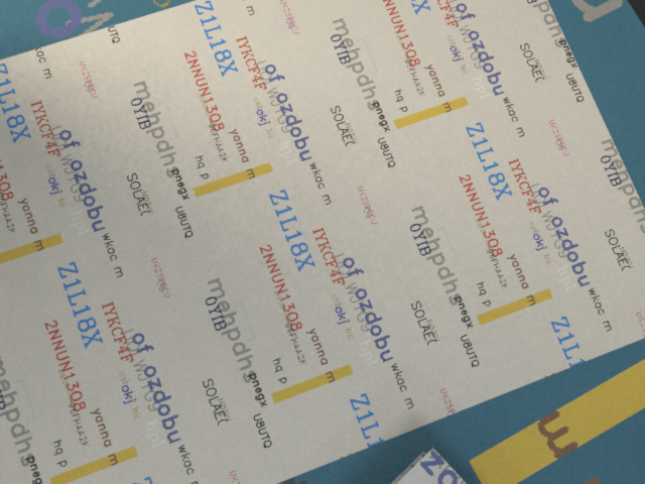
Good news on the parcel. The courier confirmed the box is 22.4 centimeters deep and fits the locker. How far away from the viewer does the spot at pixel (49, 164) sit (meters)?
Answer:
0.48 meters
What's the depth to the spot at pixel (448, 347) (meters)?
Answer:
0.479 meters
